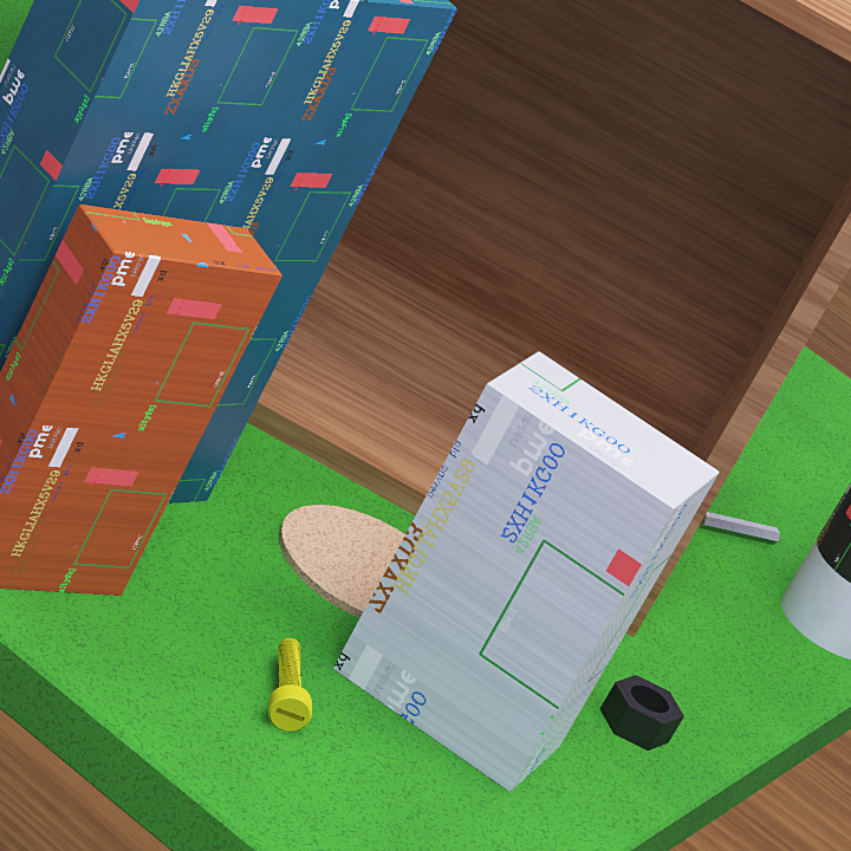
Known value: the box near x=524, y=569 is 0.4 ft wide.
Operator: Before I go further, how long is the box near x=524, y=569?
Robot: 0.6 ft
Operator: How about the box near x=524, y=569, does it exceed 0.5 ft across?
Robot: No
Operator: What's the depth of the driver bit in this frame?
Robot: 7 ft
